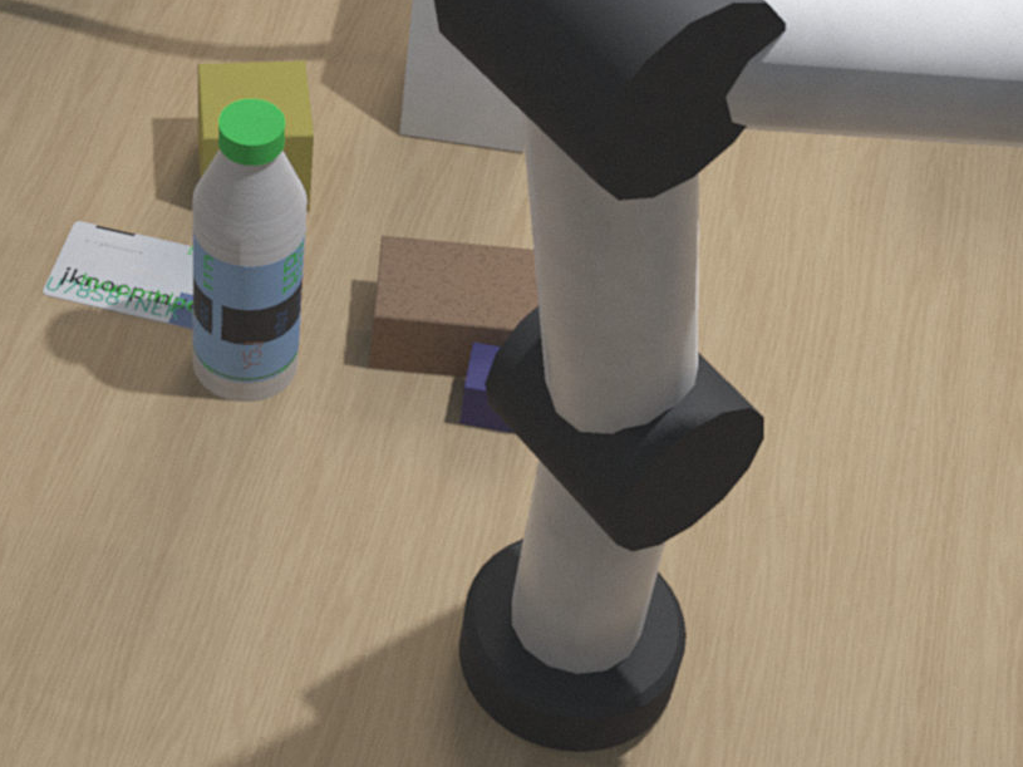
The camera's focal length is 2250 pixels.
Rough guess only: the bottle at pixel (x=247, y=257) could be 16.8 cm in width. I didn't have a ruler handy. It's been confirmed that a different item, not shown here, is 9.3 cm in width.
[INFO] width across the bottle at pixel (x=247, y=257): 5.1 cm.
